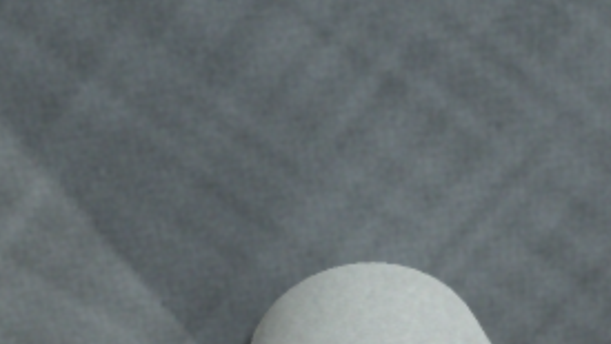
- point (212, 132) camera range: 0.187 meters
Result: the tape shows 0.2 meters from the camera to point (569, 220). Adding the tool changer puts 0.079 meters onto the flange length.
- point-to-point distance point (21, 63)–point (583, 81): 0.1 meters
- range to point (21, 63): 0.186 meters
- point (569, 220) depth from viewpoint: 0.2 meters
